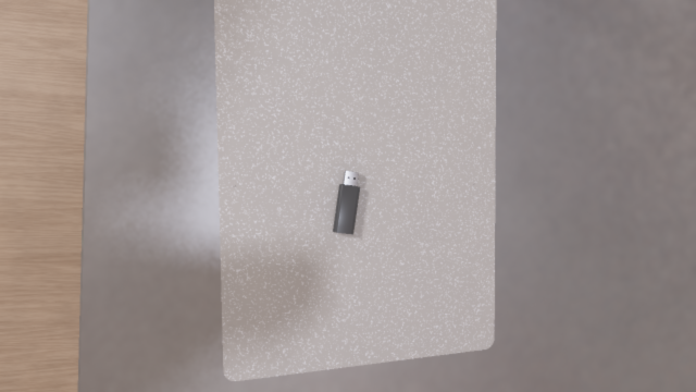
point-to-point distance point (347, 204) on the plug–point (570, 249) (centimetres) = 24.3
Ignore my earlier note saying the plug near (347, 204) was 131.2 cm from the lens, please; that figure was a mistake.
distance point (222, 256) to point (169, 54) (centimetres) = 16.4
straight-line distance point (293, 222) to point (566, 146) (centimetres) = 28.4
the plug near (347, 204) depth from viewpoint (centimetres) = 36.5
